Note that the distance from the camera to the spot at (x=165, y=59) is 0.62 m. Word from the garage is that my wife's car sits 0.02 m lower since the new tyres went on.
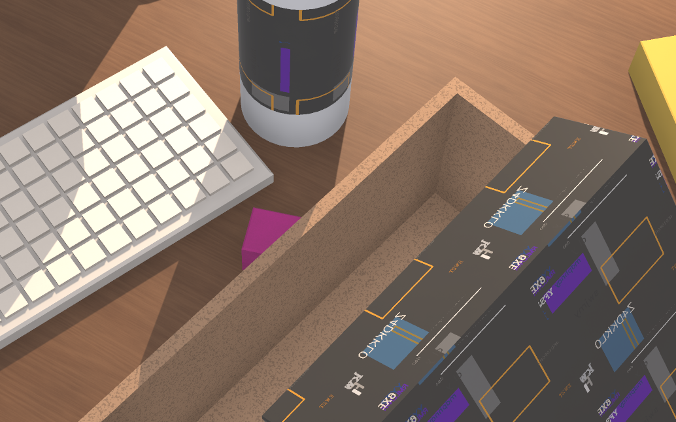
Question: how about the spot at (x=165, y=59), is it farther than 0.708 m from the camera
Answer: No

